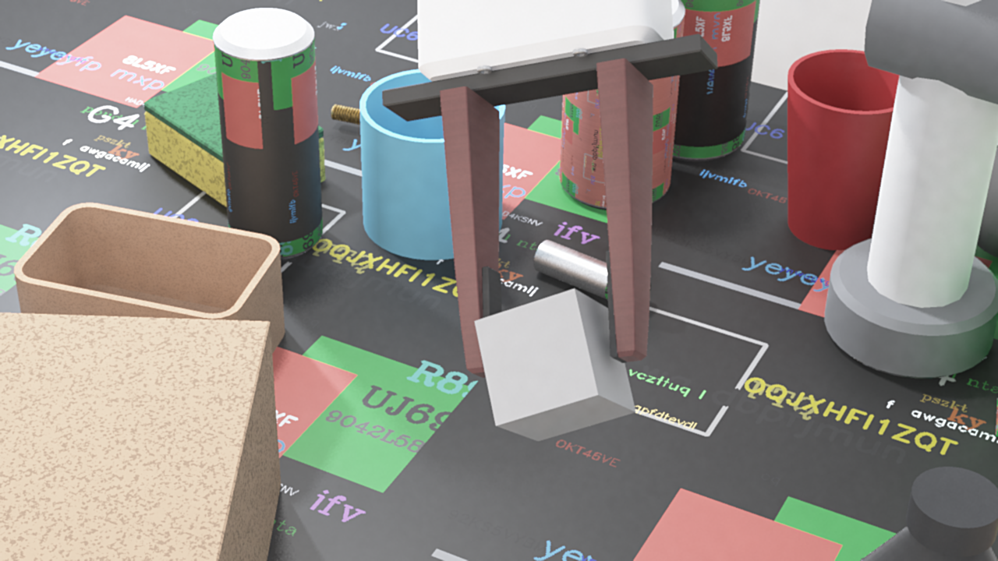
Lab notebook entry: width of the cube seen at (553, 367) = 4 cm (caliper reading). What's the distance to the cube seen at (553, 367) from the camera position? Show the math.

Actual size = 4.0 cm, as given
Opposite edges: (487, 385), (609, 349)
Apparent size = √((609 − 487)² + (385 − 349)²) = 127 px
Focal length ≈ 1830 px
Distance from the camera = focal length × actual size ÷ apparent size = 1830 × 4.0 ÷ 127 = 57.6 cm
